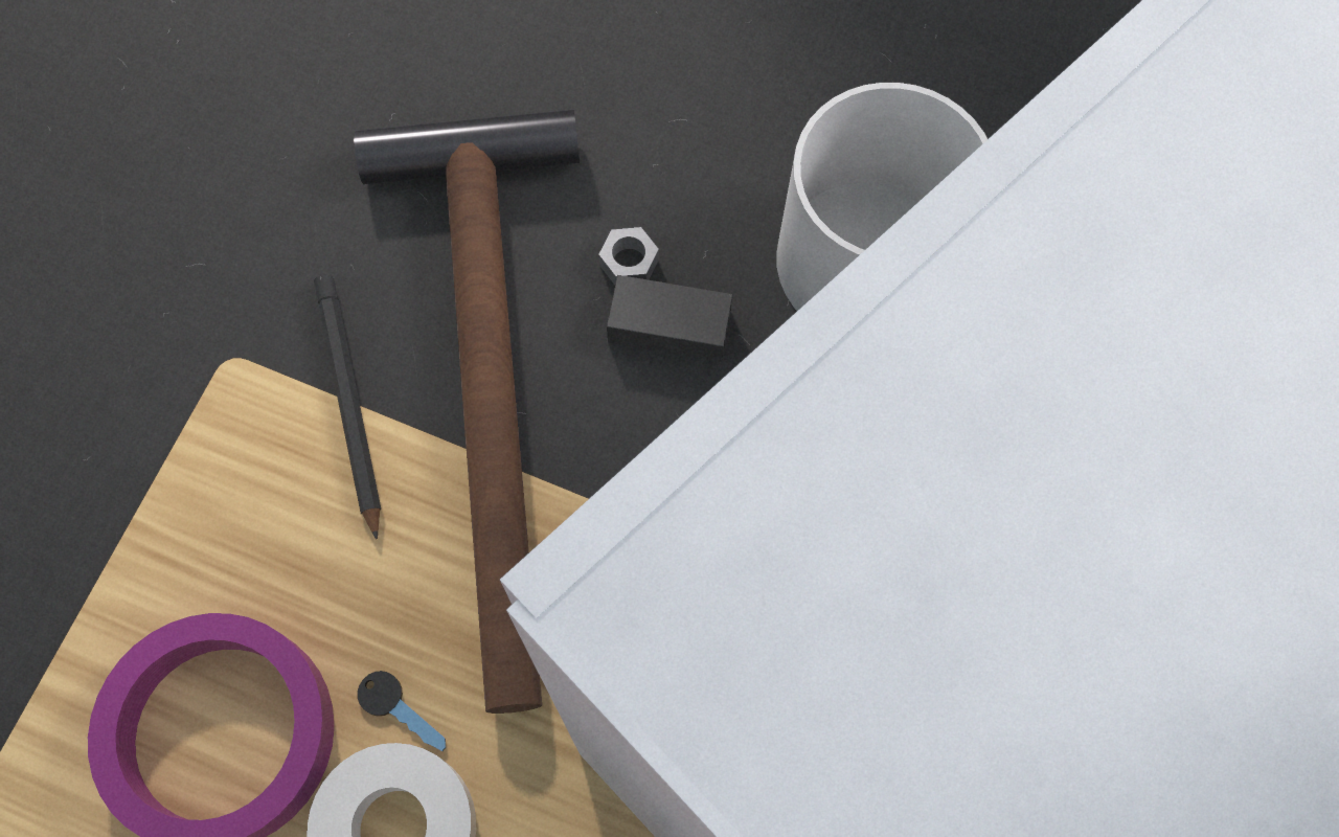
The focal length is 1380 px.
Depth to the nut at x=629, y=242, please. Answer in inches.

27.2

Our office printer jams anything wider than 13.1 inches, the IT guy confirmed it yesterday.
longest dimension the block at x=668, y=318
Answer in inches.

2.2

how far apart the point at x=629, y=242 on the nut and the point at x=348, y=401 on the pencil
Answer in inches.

6.2

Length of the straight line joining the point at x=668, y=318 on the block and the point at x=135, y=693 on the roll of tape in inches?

11.6

